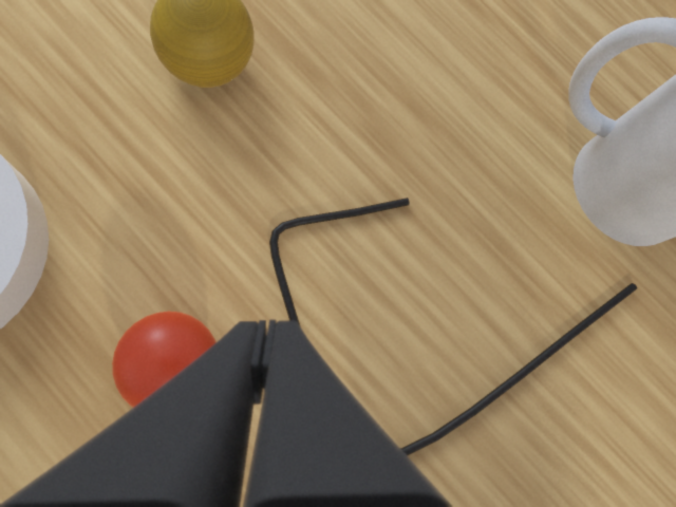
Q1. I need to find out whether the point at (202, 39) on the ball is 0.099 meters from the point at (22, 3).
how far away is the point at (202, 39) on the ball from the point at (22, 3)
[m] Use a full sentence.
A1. The segment joining the point at (202, 39) on the ball and the point at (22, 3) has a length of 0.116 meters.

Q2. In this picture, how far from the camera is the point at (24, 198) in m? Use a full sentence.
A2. Along the camera's viewing axis, the point at (24, 198) is 0.229 meters out.

